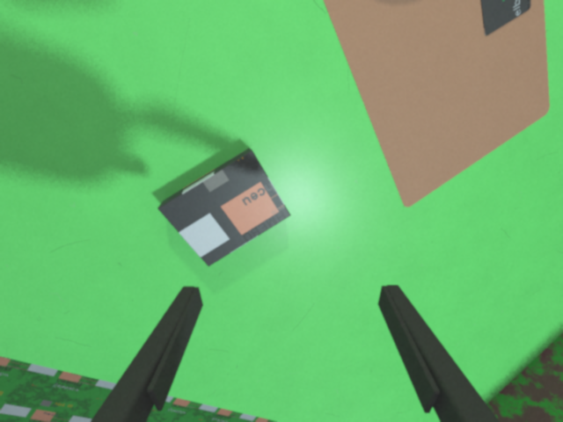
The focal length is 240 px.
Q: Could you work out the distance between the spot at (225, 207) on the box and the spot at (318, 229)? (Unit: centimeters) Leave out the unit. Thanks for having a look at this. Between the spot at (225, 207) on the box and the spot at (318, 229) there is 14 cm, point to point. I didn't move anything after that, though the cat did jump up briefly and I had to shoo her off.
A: 14
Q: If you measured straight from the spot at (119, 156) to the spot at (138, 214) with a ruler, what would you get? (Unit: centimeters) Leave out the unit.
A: 6.6
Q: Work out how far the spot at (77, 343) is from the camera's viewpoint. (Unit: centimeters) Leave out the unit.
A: 31.4
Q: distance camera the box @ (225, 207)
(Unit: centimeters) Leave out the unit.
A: 26.6
